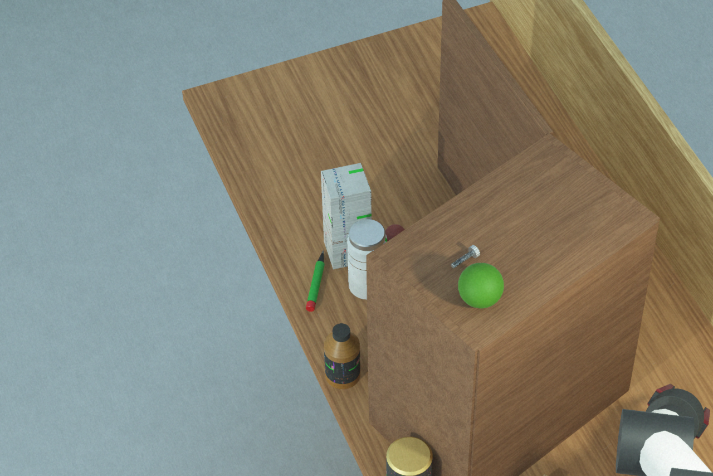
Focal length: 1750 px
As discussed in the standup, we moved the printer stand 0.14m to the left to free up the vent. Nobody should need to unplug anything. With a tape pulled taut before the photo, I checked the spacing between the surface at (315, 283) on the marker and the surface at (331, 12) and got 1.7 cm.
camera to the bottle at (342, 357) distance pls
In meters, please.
The bottle at (342, 357) sits about 2.94m away.
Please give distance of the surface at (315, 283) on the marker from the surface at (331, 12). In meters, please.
I think there's been a mix-up: it looks like 1.74m, not 1.7 cm.
